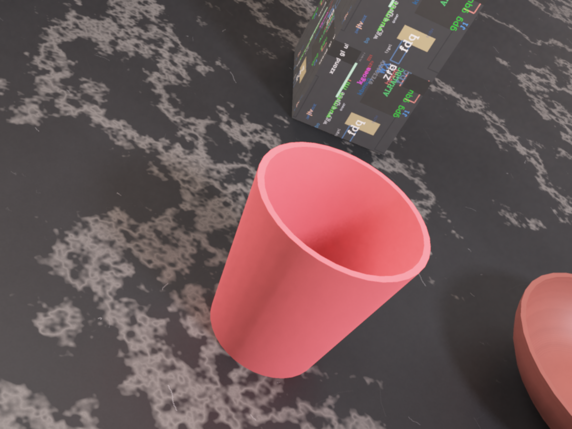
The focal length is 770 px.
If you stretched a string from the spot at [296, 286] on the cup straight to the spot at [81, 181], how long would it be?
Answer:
14 centimetres
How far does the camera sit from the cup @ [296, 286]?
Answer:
29 centimetres
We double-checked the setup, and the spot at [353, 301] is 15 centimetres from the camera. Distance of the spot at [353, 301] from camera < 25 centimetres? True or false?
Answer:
true
